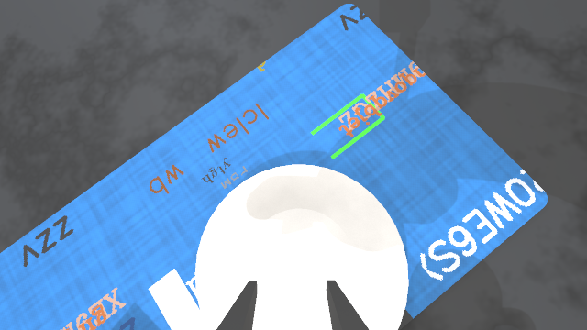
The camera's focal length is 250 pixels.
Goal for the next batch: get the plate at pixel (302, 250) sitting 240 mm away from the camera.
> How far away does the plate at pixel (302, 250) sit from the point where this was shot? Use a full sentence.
The camera depth at the plate at pixel (302, 250) is 208 mm.
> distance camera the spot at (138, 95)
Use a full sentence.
In camera coordinates, the spot at (138, 95) has a depth of 255 mm.
